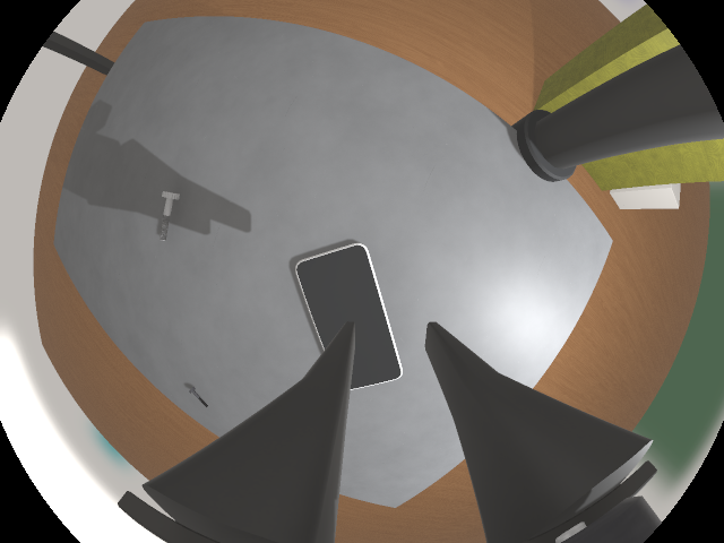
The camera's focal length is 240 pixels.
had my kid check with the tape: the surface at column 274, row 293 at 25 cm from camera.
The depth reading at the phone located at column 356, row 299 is 24 cm.
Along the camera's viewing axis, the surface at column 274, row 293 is 25 cm out.
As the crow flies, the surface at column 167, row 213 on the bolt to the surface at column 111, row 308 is 26 cm.
